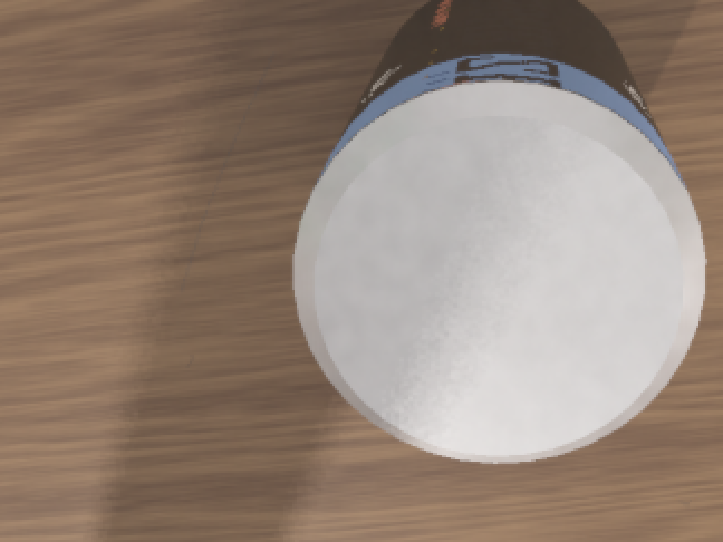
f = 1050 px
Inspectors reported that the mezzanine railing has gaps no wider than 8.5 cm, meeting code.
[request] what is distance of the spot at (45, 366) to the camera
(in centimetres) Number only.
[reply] 32.3
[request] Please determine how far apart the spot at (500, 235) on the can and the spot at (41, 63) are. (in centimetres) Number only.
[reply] 17.1
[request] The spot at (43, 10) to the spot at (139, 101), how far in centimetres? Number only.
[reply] 3.1
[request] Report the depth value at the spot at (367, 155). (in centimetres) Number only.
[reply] 15.9
